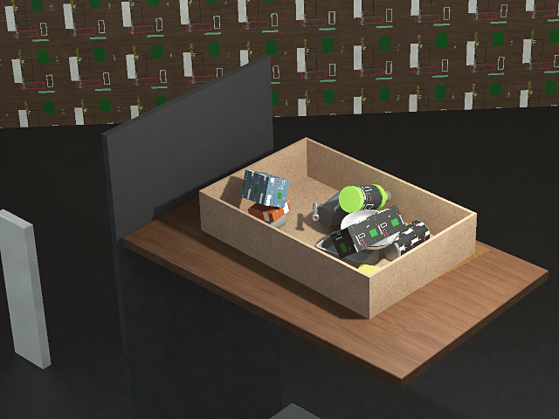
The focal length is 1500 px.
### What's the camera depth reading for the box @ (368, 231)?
roughly 363 cm

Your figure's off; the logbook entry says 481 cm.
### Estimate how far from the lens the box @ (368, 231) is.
481 cm

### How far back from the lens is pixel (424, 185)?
roughly 797 cm

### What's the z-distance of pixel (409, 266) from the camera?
roughly 481 cm

